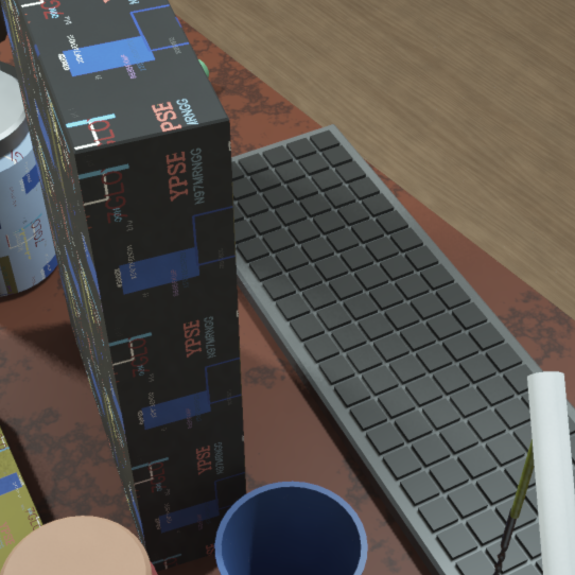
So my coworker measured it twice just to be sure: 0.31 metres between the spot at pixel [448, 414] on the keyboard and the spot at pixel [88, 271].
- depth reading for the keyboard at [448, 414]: 0.75 metres.
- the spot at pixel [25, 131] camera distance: 0.78 metres.
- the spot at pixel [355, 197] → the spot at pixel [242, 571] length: 0.36 metres.
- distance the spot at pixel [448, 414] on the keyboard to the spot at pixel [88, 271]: 0.31 metres.
